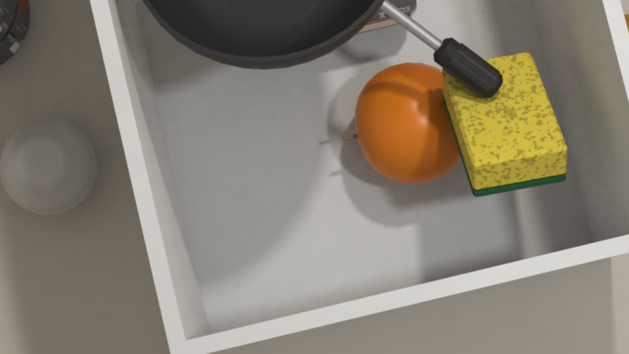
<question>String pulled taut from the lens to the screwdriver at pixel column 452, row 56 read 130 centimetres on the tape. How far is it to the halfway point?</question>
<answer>65 centimetres</answer>
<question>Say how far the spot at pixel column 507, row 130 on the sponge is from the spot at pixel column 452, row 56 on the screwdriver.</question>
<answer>7.6 centimetres</answer>
